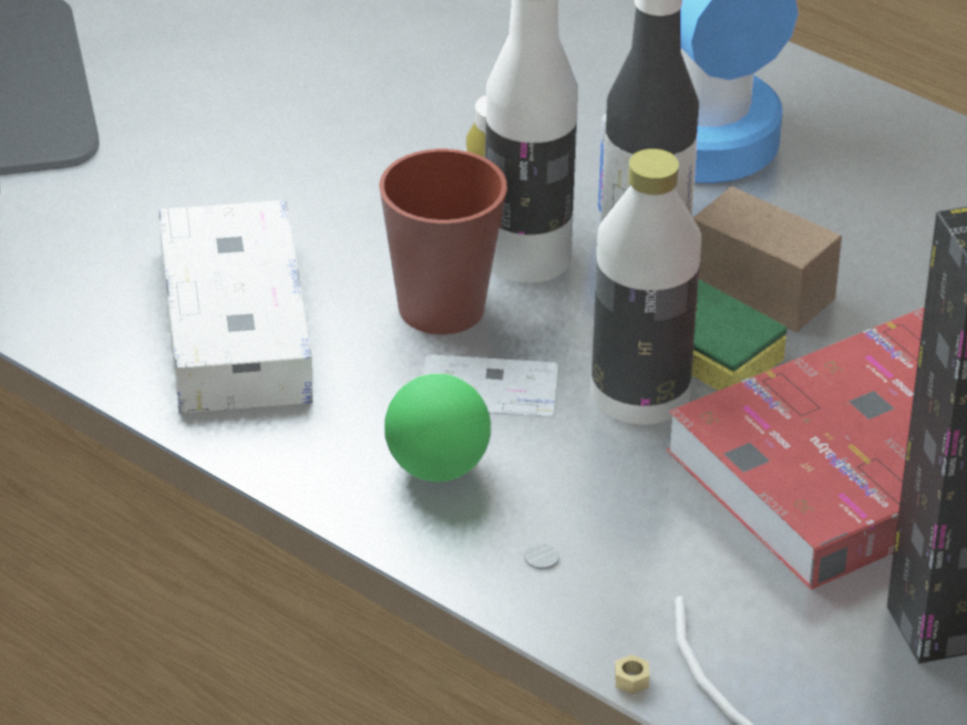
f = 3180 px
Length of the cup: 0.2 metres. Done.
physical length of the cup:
0.2 metres
